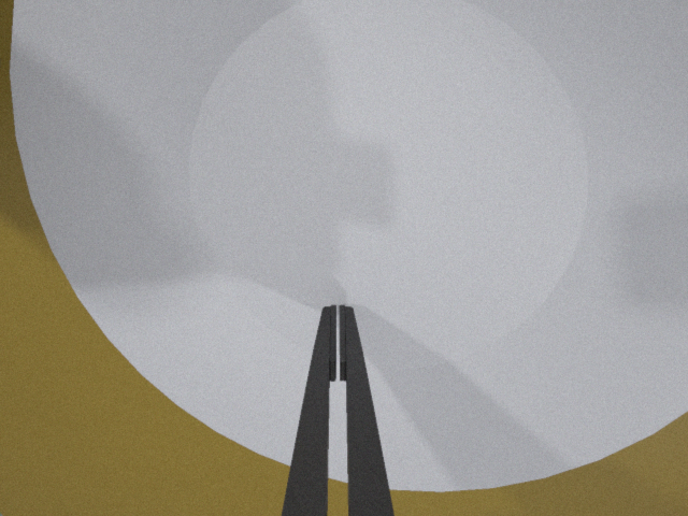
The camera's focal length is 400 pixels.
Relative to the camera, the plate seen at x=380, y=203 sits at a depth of 0.11 m.
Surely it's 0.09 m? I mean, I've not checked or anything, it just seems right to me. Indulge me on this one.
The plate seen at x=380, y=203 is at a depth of 0.11 m.
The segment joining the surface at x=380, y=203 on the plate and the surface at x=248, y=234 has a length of 0.04 m.
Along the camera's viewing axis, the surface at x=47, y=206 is 0.11 m out.
